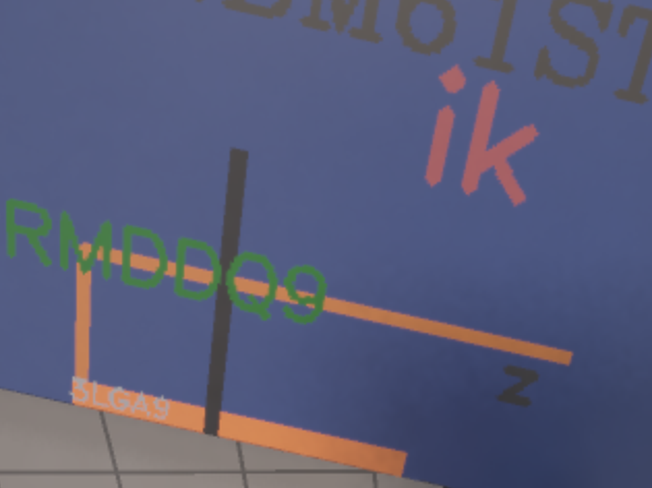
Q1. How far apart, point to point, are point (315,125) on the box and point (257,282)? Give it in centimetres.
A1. 2 cm

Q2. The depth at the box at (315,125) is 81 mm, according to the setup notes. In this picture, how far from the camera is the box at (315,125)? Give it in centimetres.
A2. 8.1 cm

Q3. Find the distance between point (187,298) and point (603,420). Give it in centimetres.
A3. 5.3 cm

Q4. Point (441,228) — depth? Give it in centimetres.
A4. 8.1 cm

